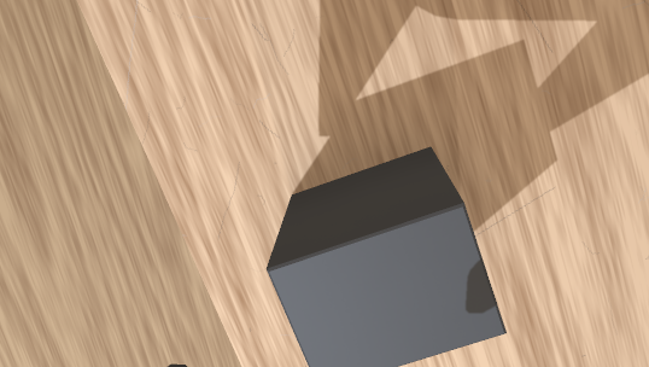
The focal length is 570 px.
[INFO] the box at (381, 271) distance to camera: 17 cm
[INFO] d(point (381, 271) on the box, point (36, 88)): 16 cm
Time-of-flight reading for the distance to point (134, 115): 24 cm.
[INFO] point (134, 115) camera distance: 24 cm
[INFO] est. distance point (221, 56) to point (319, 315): 11 cm
